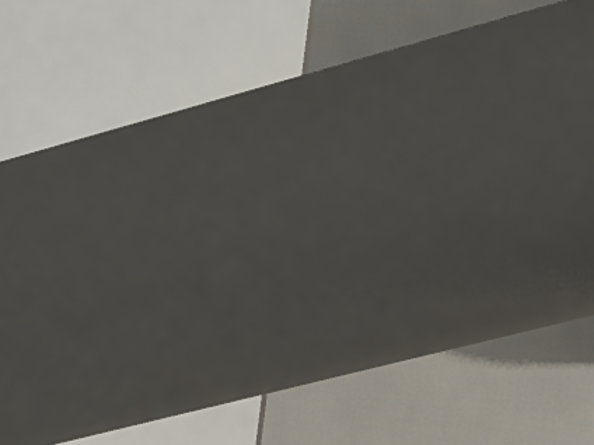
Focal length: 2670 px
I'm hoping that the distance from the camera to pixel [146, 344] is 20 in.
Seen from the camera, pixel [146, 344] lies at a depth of 26.8 in.
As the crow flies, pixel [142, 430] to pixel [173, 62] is 9.5 in.
